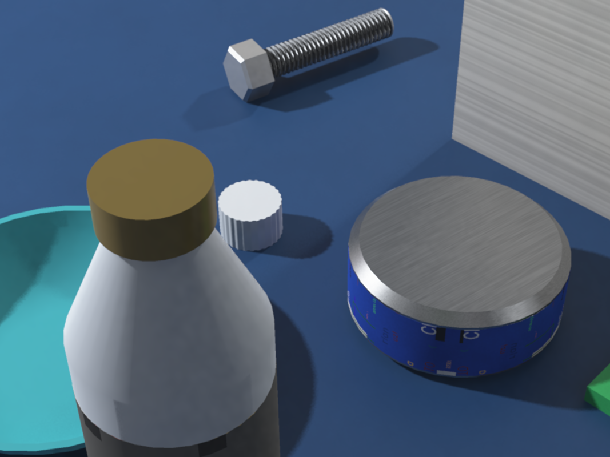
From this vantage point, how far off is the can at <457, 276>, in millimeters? The distance from the camera to the can at <457, 276> is 439 mm.
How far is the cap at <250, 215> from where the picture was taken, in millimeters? The camera is separated from the cap at <250, 215> by 493 mm.
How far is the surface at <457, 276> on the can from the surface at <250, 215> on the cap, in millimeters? The direct distance between the surface at <457, 276> on the can and the surface at <250, 215> on the cap works out to 99 mm.
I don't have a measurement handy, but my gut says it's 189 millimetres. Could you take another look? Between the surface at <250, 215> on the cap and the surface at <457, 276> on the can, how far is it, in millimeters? The distance from the surface at <457, 276> on the can to the surface at <250, 215> on the cap is 99 mm.
